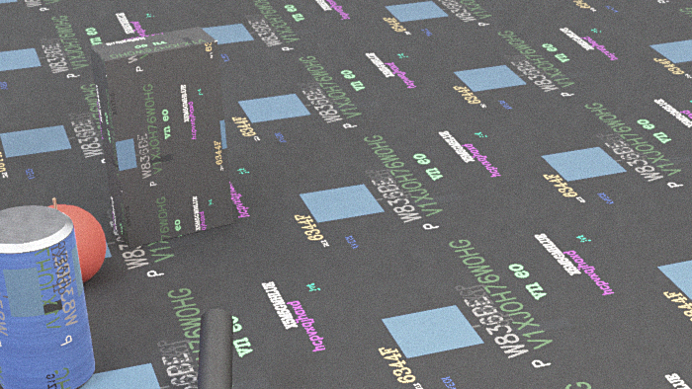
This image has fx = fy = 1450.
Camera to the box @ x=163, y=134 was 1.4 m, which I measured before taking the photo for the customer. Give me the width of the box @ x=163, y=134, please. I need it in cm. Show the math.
Depth = 140.0 cm, as given
Endpoints: (103, 145), (224, 129)
Apparent span = sqrt((224 - 103)^2 + (145 - 129)^2) = 122 px
Actual span = depth * apparent span / focal length = 140.0 * 122 / 1450 = 11.8 cm
